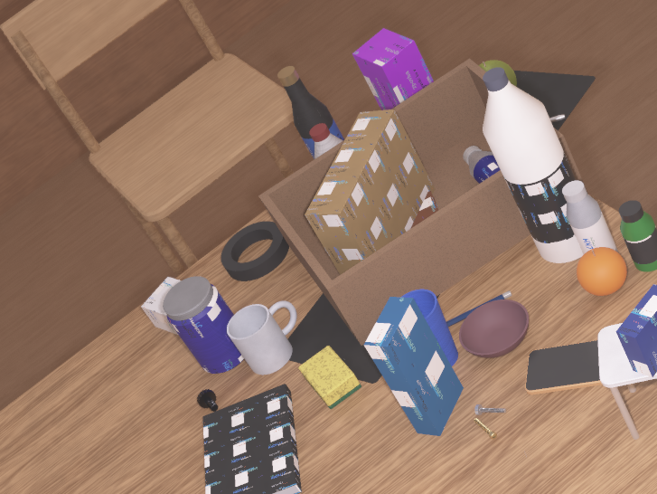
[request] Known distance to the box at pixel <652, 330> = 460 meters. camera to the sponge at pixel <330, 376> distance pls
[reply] Approx. 2.03 meters.
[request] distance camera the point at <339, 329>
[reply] Approx. 2.14 meters.
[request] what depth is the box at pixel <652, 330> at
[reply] About 1.64 meters, going by the photo. Is 460 meters a typo?
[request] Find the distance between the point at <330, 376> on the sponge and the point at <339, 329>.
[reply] Approx. 0.13 meters.
